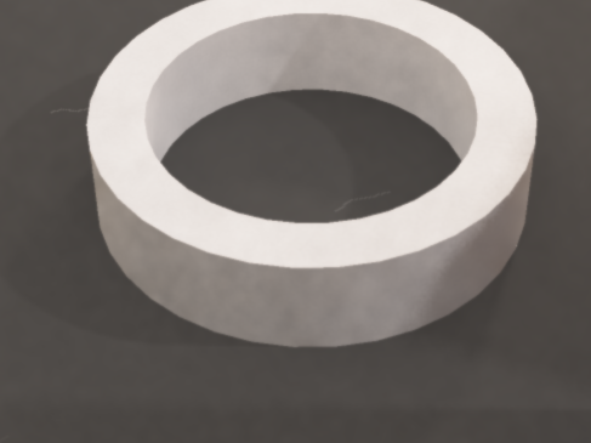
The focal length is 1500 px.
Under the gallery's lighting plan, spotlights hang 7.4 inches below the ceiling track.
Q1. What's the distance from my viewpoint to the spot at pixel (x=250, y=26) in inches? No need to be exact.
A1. Approximately 15 inches

